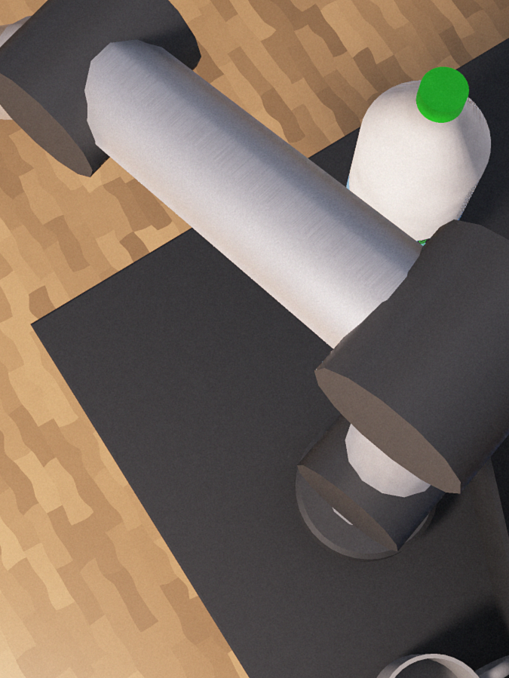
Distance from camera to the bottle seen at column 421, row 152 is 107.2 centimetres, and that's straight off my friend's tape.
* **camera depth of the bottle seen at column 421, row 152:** 107.2 centimetres
